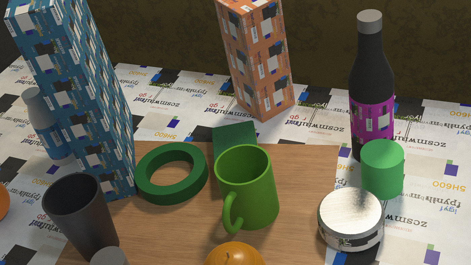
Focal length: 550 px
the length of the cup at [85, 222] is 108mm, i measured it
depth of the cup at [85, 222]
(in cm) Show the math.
Physical size ~ 10.8 cm (given)
Opposite edges: (61, 177), (100, 249)
Size in the image = sqrt((100 - 61)**2 + (249 - 177)**2) = 82 px
Distance from the camera = focal length * physical size / size in the image = 550 * 10.8 / 82 = 72.4 cm
